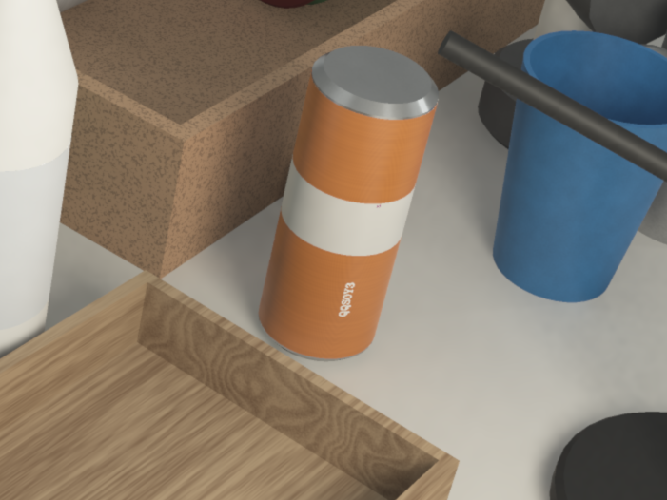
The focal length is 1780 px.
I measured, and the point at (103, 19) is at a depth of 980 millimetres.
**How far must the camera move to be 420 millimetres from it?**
560 millimetres

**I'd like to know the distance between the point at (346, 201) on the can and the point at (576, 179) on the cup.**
around 131 millimetres

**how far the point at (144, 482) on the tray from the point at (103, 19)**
around 362 millimetres

